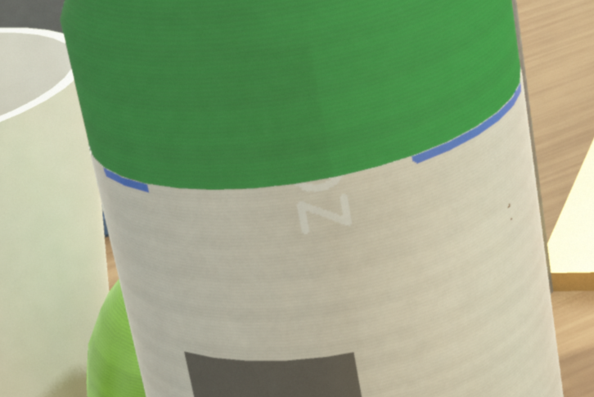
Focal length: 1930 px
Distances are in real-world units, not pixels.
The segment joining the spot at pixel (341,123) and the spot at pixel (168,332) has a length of 0.047 metres.
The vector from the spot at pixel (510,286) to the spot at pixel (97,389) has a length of 0.13 metres.
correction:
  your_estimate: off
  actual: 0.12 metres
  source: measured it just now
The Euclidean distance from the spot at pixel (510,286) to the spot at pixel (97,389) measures 0.12 metres.
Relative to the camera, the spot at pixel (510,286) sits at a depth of 0.269 metres.
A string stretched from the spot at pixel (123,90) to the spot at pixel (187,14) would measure 0.015 metres.
